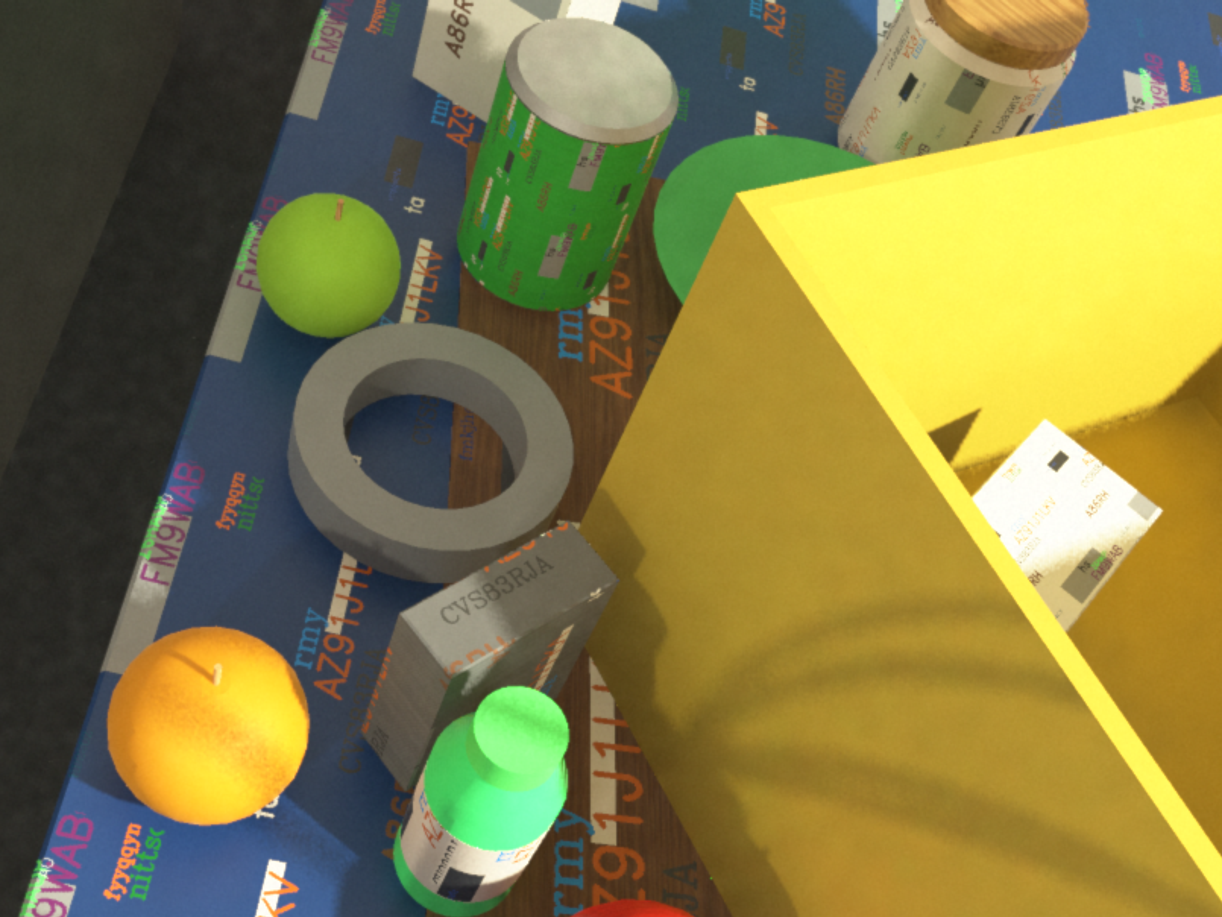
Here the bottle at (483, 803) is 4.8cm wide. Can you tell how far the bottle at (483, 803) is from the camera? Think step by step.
Real size = 4.8 cm (as stated)
Opposite edges: (423, 770), (546, 831)
Size in pixels = √((546 − 423)² + (831 − 770)²) = 137 px
Focal length ≈ 1570 px
Distance = focal length × real size ÷ size in pixels = 1570 × 4.8 ÷ 137 = 55.0 cm
